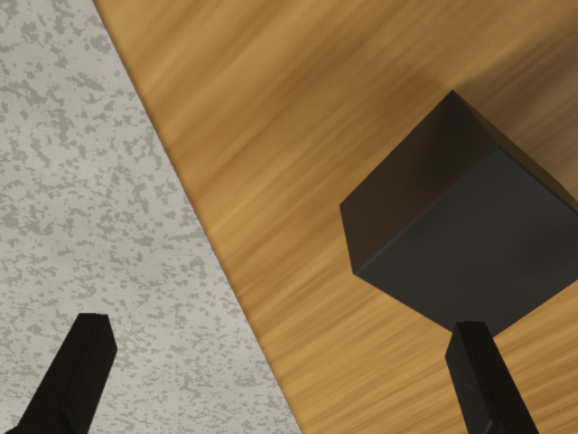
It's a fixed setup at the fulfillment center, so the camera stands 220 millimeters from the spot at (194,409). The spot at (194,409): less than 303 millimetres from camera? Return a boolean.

True

